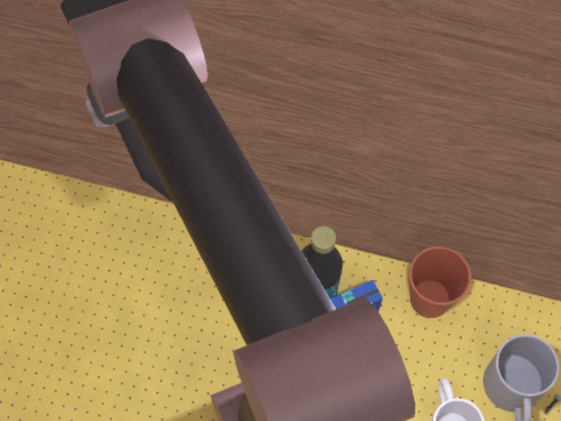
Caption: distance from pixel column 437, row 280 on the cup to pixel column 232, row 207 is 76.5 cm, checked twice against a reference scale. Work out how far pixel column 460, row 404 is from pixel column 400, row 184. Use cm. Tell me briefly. It comes to 111.8 cm.
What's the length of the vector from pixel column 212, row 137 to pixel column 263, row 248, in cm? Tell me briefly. I get 14.1 cm.
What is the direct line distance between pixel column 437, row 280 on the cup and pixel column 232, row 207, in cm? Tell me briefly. I get 76.5 cm.
